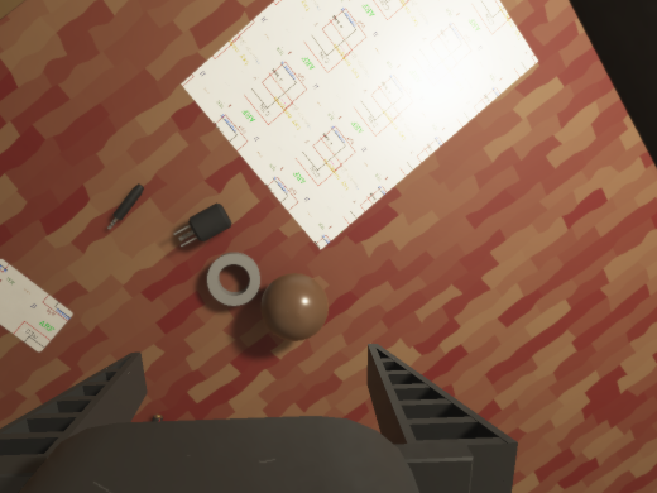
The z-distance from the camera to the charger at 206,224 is 40.4 centimeters.
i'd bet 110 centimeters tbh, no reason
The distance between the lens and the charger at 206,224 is 40.4 centimeters.
